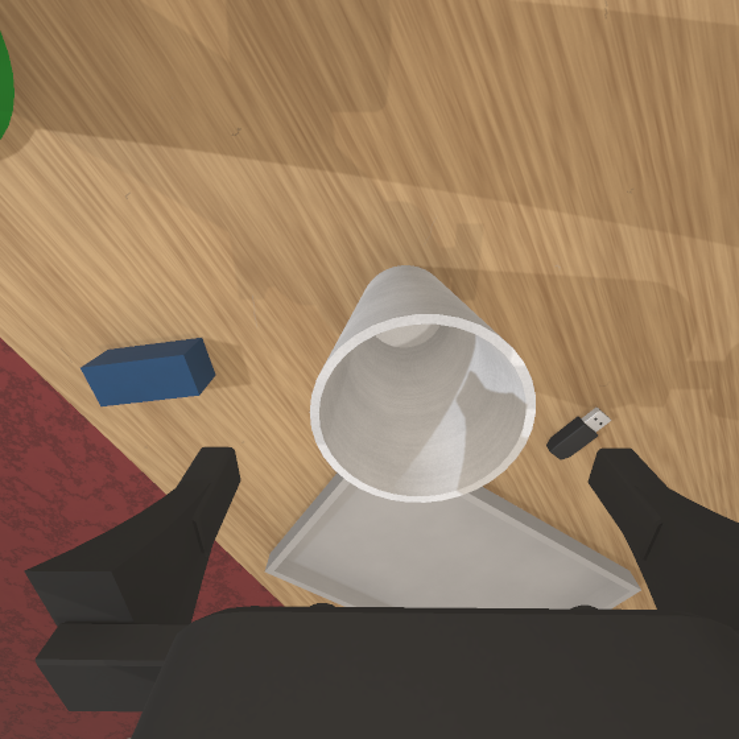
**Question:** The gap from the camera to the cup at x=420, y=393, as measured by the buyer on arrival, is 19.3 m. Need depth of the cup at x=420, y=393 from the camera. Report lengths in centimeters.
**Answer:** Roughly 19.3 cm. The 19.3 m figure must have the wrong number or unit.

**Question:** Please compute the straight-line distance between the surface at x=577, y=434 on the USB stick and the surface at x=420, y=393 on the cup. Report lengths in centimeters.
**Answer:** 12.6 cm

